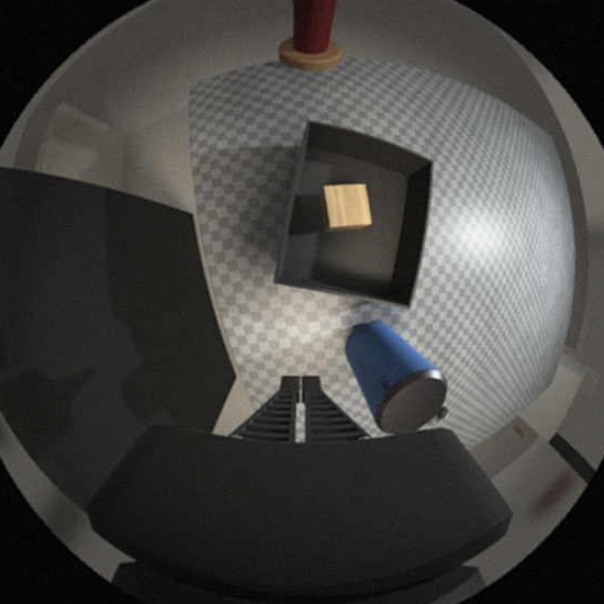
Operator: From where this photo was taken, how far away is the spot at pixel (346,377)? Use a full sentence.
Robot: The depth of the spot at pixel (346,377) is 258 mm.
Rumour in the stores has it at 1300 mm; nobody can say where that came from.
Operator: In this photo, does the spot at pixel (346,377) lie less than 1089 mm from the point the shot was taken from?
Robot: yes
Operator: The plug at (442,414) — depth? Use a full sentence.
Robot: The plug at (442,414) sits 272 mm from the camera.
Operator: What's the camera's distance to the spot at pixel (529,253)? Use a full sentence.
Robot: Along the camera's viewing axis, the spot at pixel (529,253) is 223 mm out.
